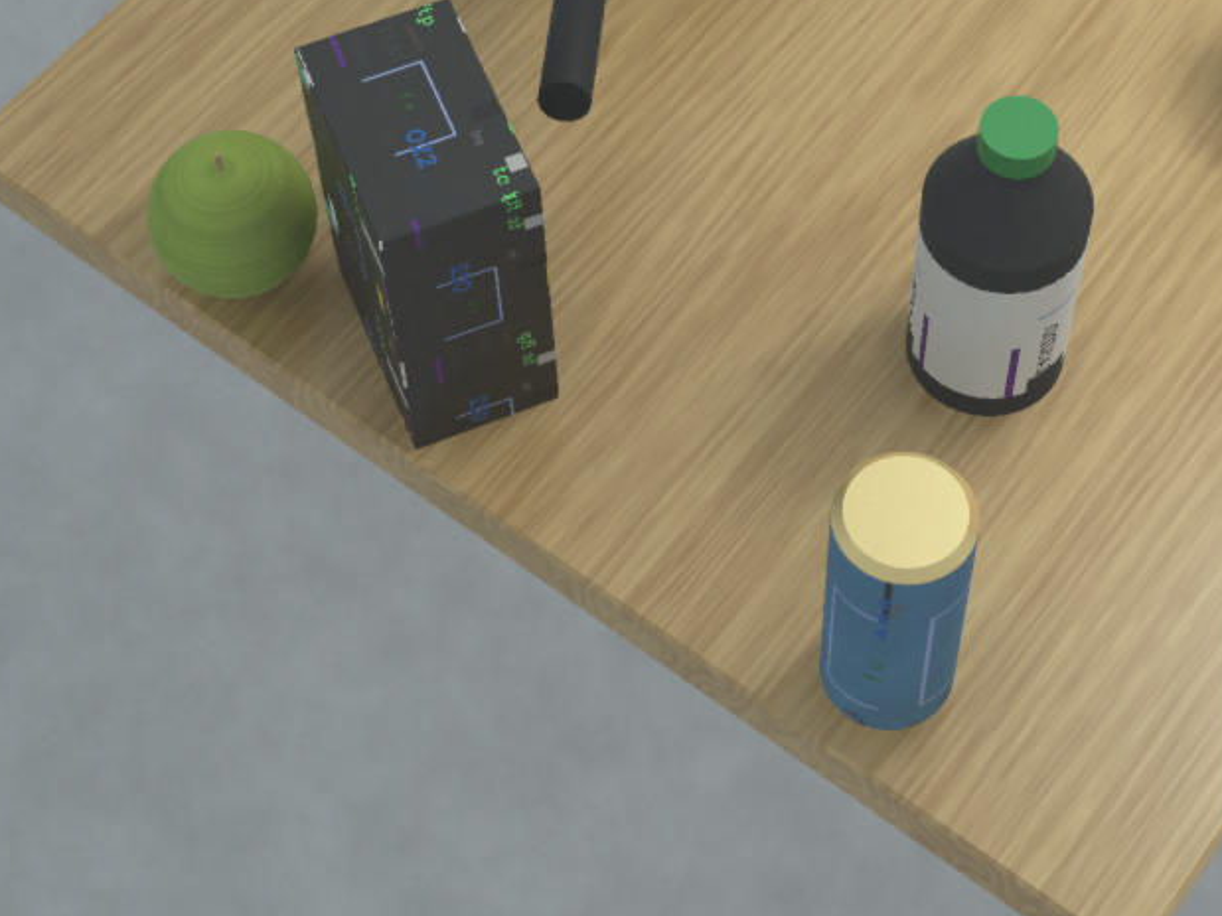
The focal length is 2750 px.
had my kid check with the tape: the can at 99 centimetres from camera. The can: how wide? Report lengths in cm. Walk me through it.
Distance from the camera = 99.0 cm (given)
Opposite edges: (827, 586), (966, 596)
Size in pixels = √((966 − 827)² + (596 − 586)²) = 139 px
Physical size = distance from the camera × size in pixels ÷ focal length = 99.0 × 139 ÷ 2750 = 5.0 cm
